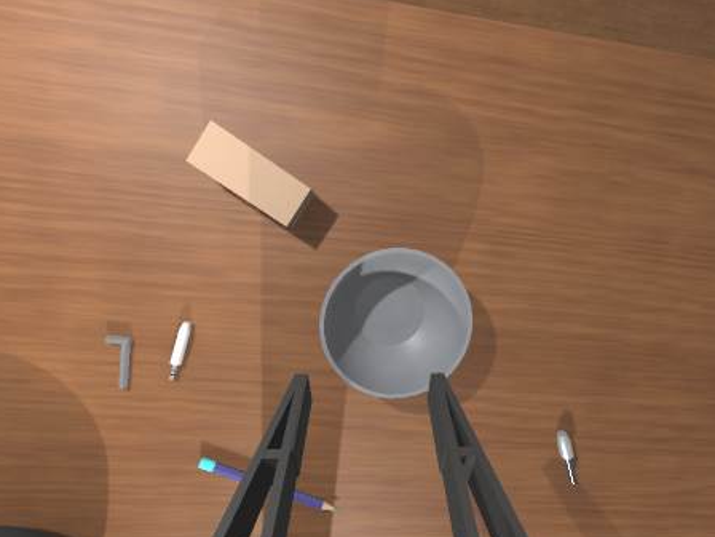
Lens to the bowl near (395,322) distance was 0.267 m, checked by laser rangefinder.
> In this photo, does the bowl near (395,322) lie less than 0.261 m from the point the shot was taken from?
No
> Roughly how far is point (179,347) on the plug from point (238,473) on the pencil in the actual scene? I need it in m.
0.12 m
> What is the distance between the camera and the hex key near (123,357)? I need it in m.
0.261 m
